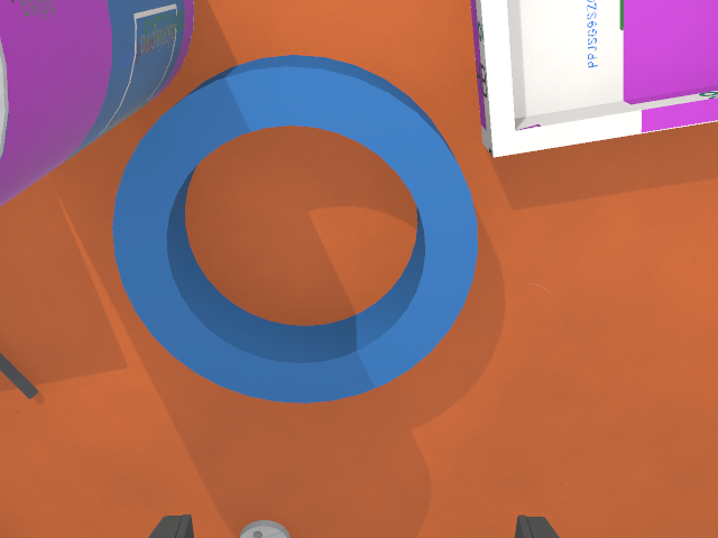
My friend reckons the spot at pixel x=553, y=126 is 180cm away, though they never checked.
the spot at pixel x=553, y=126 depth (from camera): 18.9cm
